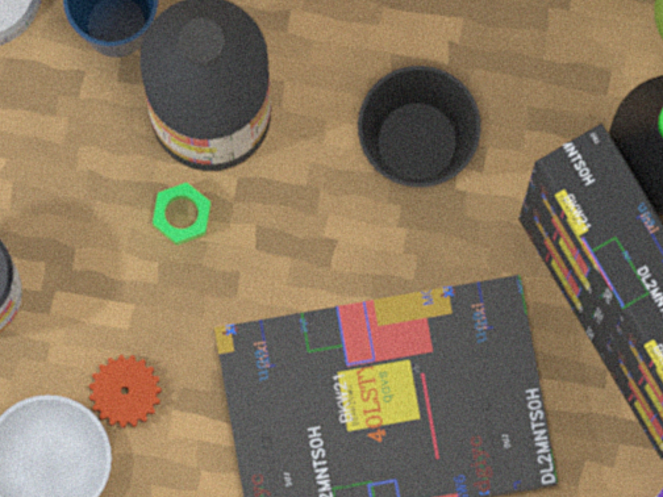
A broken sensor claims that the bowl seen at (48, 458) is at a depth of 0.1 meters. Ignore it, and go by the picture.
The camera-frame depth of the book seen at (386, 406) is 3.7 meters.
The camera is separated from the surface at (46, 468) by 3.7 meters.
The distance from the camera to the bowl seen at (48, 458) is 3.7 meters.
